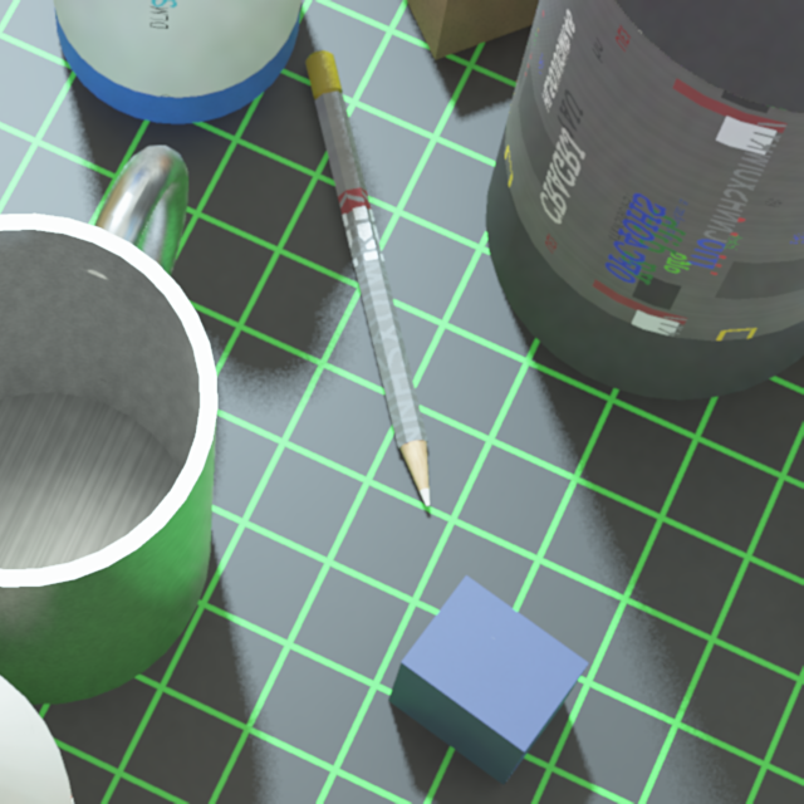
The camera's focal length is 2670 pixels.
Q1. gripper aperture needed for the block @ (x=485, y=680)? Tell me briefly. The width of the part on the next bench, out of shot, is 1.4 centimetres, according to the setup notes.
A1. The true width of the block @ (x=485, y=680) is 3.2 centimetres.

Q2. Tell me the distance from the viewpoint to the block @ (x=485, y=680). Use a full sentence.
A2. The z-distance from the camera to the block @ (x=485, y=680) is 56 centimetres.

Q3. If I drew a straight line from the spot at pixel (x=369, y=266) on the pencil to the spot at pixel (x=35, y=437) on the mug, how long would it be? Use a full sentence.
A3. Measured point to point, the spot at pixel (x=369, y=266) on the pencil and the spot at pixel (x=35, y=437) on the mug are 8.7 centimetres apart.

